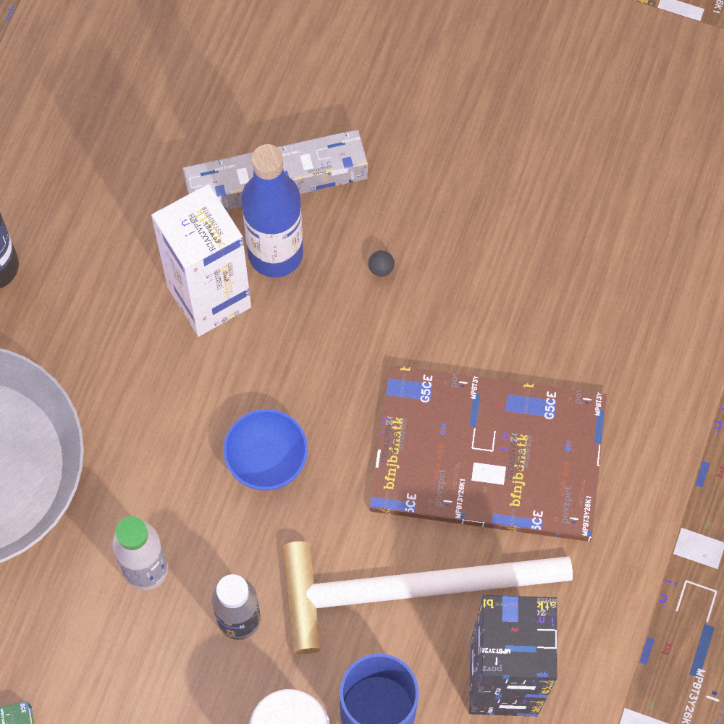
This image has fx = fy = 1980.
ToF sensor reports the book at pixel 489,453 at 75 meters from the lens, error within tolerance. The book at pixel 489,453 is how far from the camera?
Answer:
About 2.05 meters, going by the photo. Is 75 meters a typo?
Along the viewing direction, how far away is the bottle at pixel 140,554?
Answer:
approximately 1.91 meters
